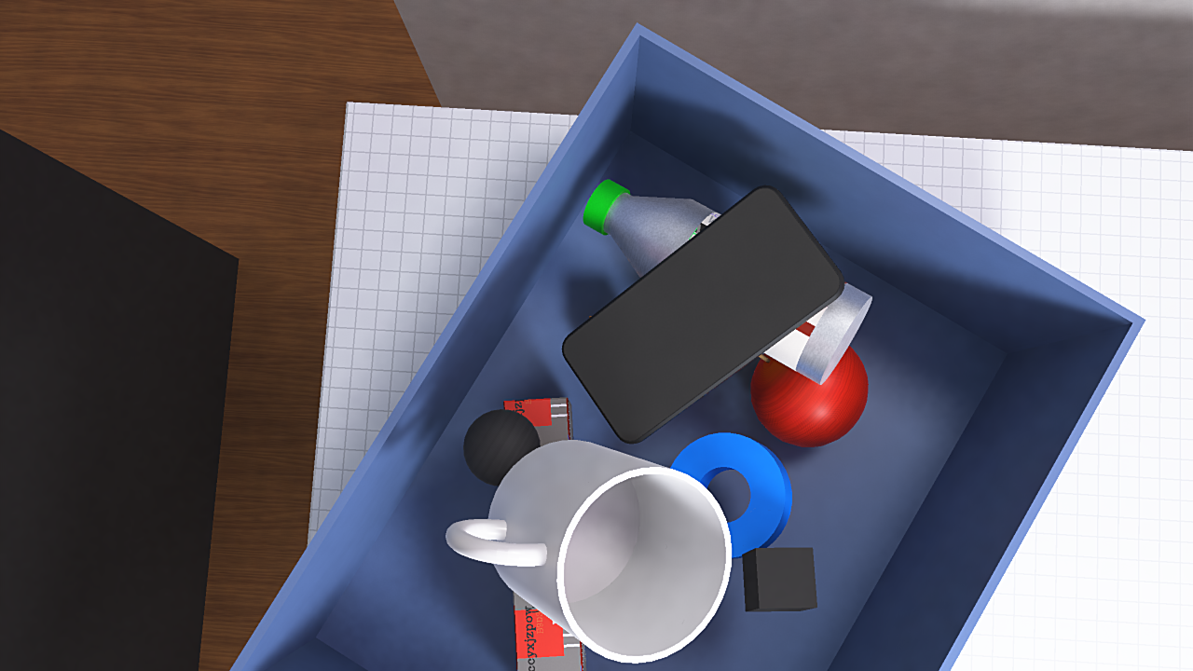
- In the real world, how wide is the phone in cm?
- 7.1cm
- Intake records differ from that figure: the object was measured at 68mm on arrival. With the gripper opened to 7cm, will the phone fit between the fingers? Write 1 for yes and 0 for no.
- 1
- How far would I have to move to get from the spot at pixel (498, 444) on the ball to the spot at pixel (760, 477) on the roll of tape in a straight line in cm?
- 14.7cm
